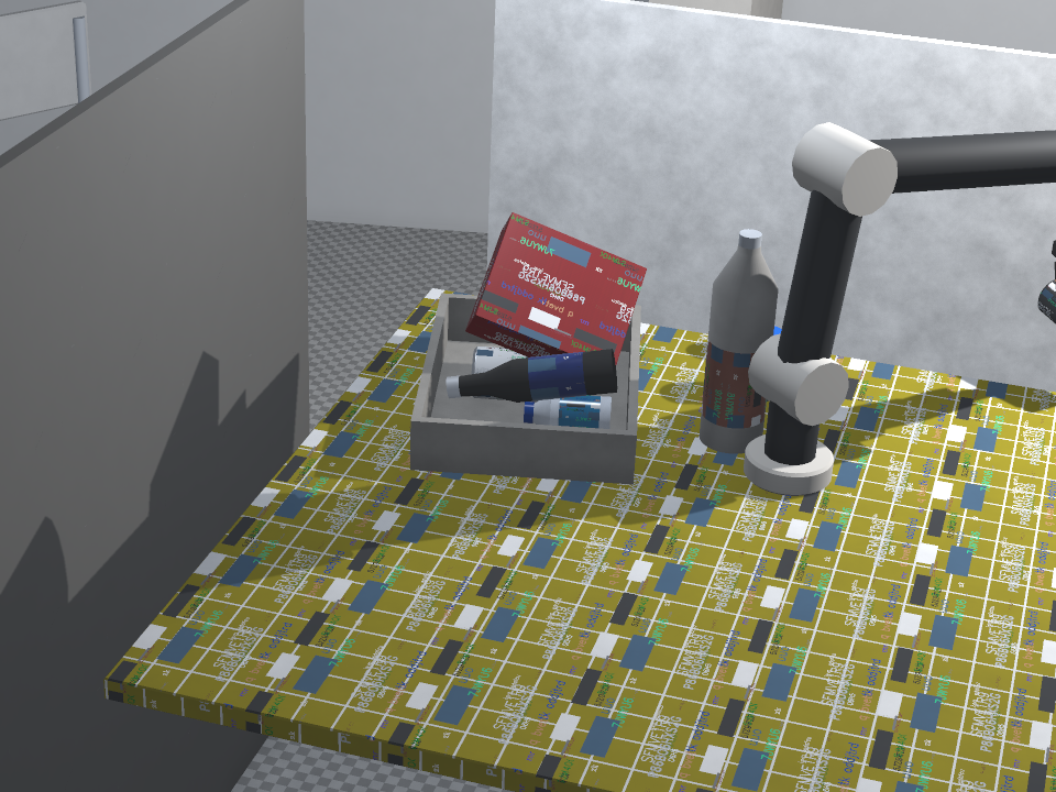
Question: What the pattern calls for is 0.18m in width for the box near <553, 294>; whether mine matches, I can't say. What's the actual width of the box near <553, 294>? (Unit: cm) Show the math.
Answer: Depth ~ 283.5 cm
Opposite edges: (486, 272), (629, 323)
Span in the image = sqrt((629 - 486)**2 + (323 - 272)**2) = 152 px
Focal length ~ 2030 px
Real span = depth * span in the image / focal length = 283.5 * 152 / 2030 = 21.2 cm
